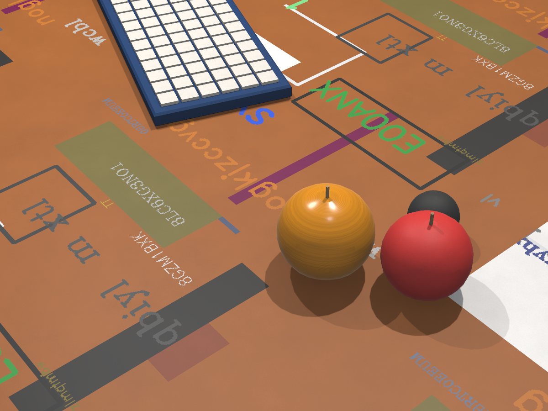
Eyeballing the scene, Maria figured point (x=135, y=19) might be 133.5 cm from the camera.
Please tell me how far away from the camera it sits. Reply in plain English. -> In camera coordinates, point (x=135, y=19) has a depth of 94.8 cm.
